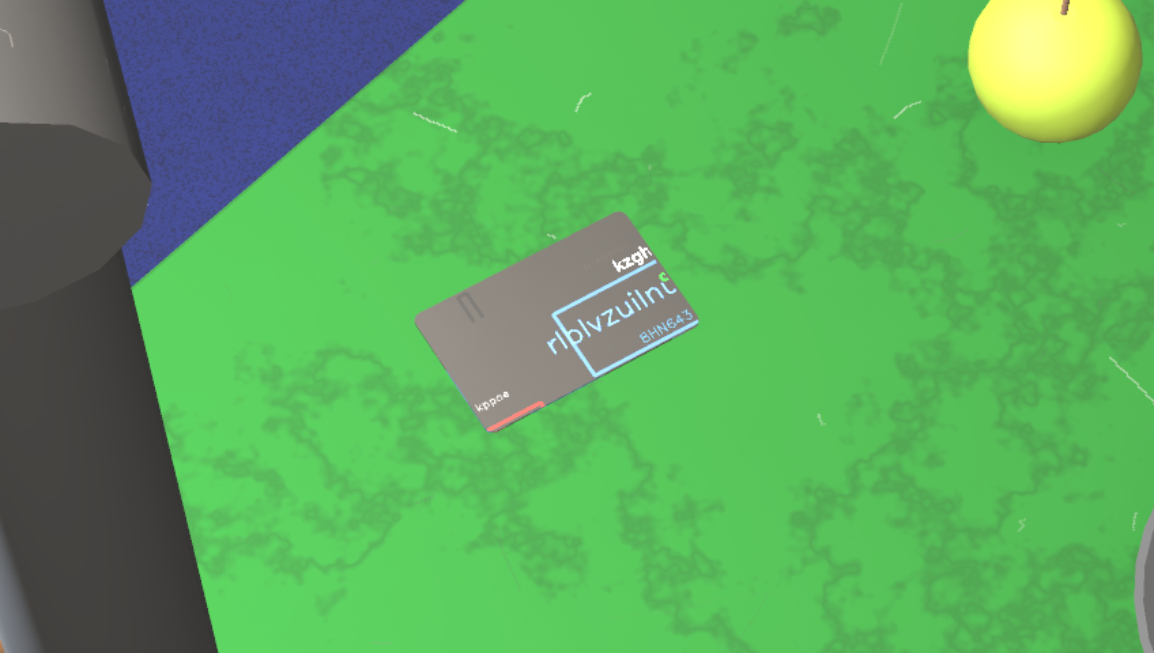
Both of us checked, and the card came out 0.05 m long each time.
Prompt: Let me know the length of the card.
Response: 0.05 m

